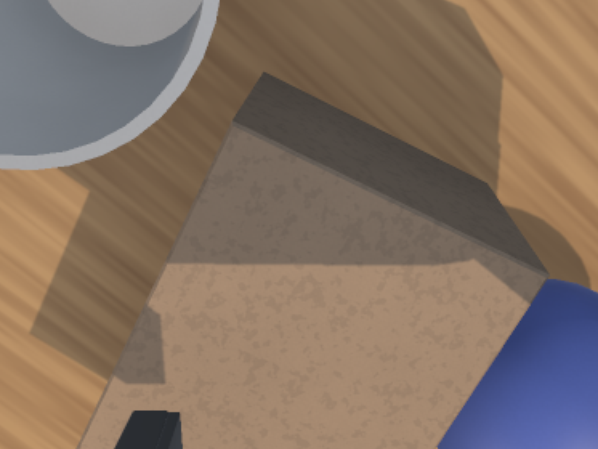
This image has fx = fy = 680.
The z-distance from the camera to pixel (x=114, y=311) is 10 inches.
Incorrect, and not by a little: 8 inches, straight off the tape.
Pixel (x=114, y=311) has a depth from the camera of 8 inches.
